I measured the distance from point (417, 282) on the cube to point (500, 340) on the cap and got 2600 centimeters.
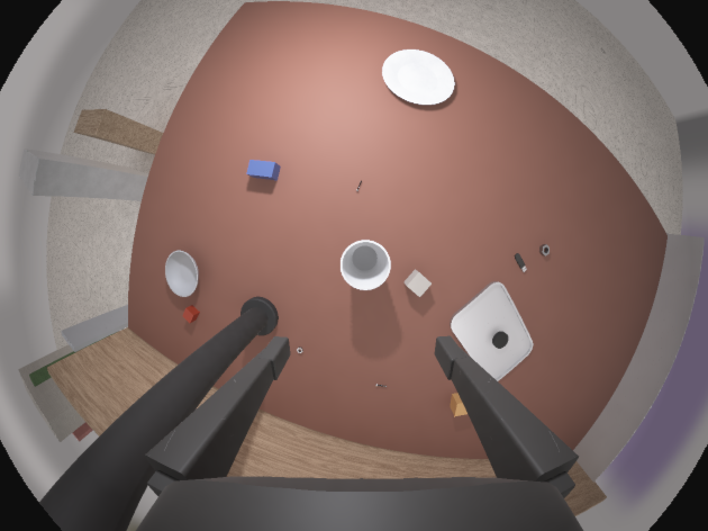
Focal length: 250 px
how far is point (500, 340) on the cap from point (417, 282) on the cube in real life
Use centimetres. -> Roughly 27.8 centimeters. The 2600 centimeters figure must have the wrong number or unit.
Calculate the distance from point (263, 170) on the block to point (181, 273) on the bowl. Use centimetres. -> Around 34.5 centimeters
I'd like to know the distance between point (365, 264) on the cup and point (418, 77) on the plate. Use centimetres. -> Around 46 centimeters
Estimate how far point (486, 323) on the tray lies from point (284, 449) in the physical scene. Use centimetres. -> Around 59 centimeters
